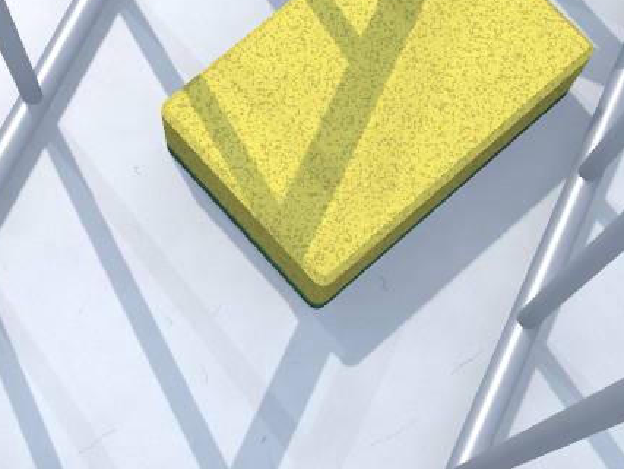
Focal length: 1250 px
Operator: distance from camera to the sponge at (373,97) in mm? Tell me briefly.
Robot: The sponge at (373,97) is at a depth of 338 mm.
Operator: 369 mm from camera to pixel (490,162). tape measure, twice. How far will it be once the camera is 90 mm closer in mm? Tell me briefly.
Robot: That comes to 279 mm.
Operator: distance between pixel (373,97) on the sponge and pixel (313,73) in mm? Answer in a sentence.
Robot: The vector from pixel (373,97) on the sponge to pixel (313,73) has a length of 17 mm.
